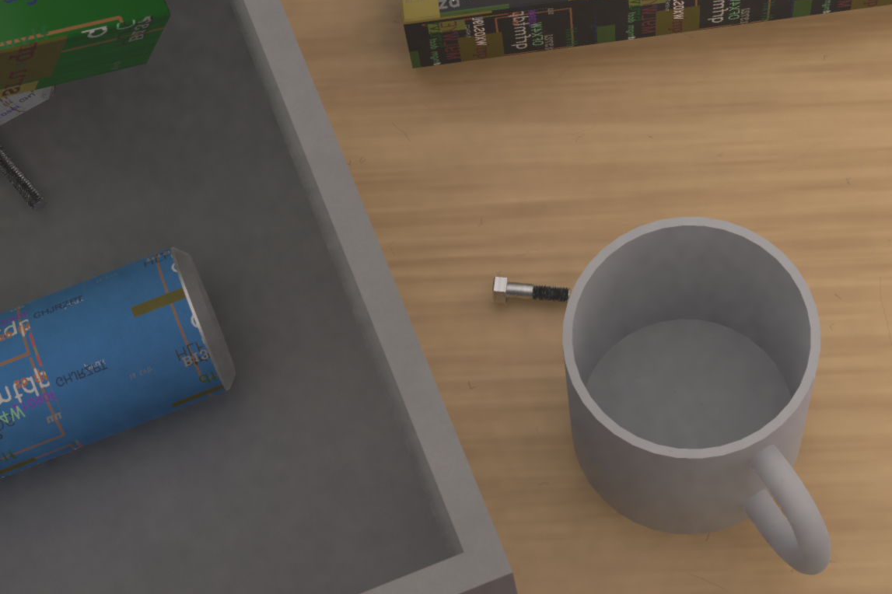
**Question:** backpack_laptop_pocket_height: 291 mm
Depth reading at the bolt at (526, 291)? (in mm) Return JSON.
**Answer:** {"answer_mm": 804}

